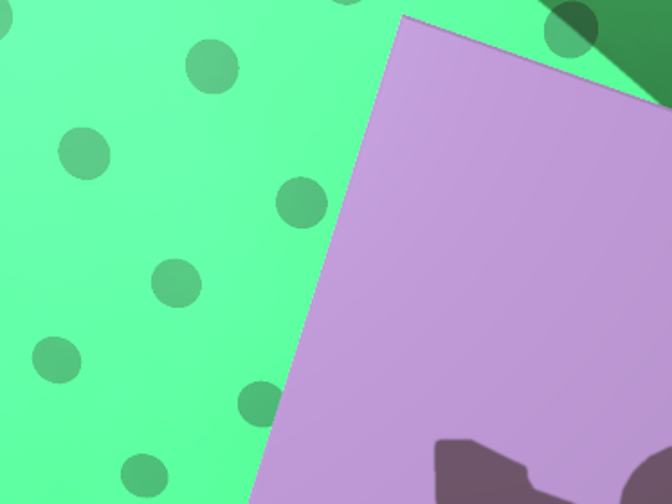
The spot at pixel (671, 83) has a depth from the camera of 27 cm.
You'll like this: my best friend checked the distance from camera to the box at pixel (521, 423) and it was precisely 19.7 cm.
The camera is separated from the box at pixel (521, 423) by 19.7 cm.
